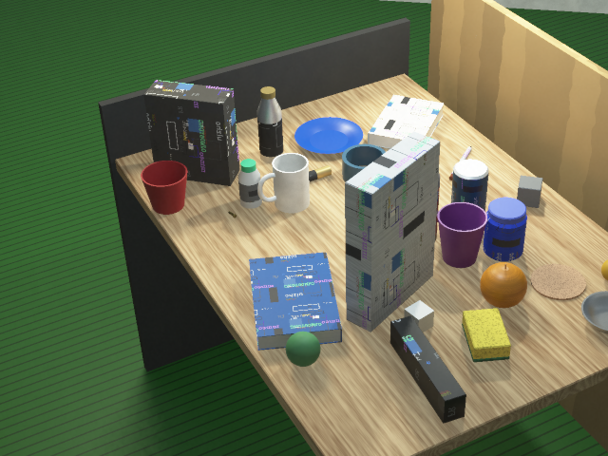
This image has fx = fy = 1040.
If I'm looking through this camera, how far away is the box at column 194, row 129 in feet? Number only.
6.8

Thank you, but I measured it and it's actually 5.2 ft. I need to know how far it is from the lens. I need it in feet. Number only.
5.2

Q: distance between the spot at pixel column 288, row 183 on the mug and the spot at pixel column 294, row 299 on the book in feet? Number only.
0.7

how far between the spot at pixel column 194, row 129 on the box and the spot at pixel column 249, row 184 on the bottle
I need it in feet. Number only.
0.4

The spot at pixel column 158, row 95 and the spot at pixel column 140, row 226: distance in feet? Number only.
1

